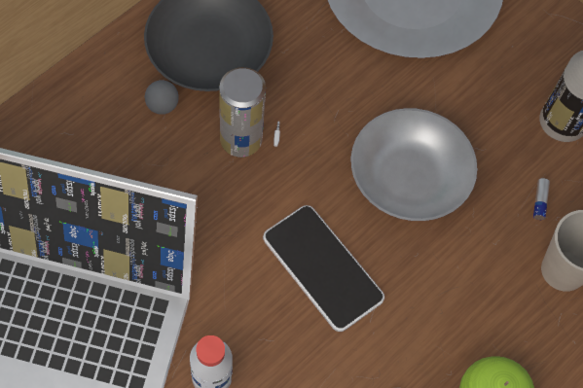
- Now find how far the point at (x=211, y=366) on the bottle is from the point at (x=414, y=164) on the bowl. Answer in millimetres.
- 387 millimeters
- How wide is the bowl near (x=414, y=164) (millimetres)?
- 149 millimeters
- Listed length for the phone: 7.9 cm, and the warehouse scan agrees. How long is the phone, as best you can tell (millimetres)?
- 79 millimeters
